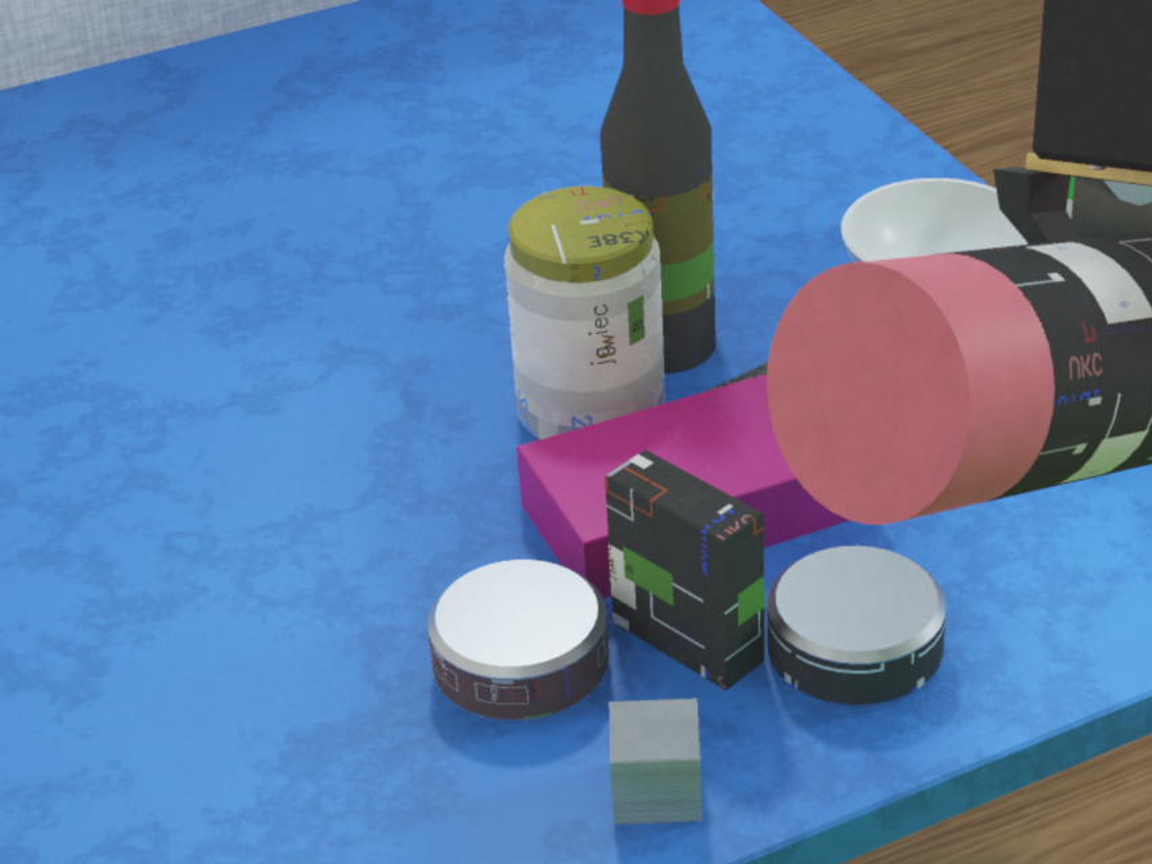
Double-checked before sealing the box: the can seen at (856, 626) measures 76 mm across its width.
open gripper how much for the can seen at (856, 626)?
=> 76 mm
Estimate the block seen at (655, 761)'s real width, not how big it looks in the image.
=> 36 mm
